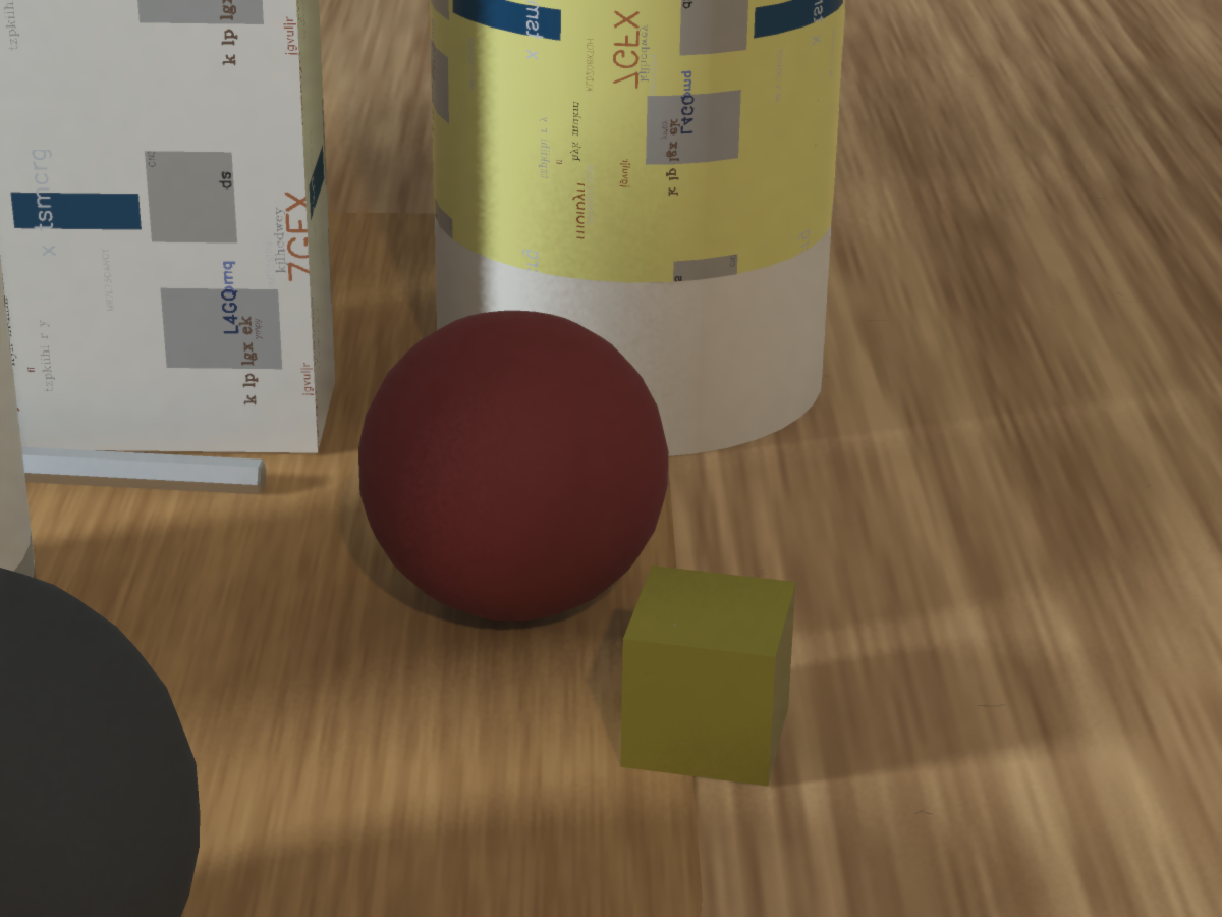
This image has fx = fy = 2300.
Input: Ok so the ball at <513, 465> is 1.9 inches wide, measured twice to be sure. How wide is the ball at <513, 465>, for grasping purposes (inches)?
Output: 1.9 inches.
